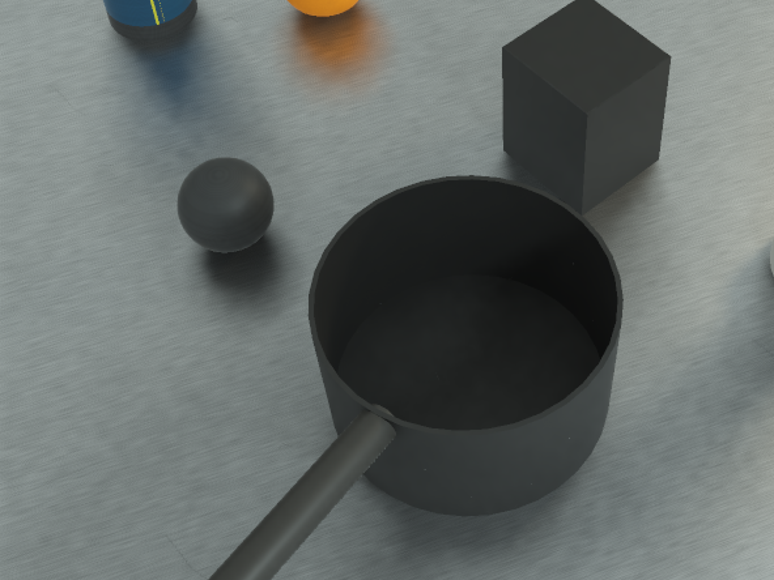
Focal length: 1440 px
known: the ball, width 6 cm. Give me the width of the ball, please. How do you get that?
True span = 6.0 cm (from the question)
There's nothing to calculate: the width is 6.0 cm.
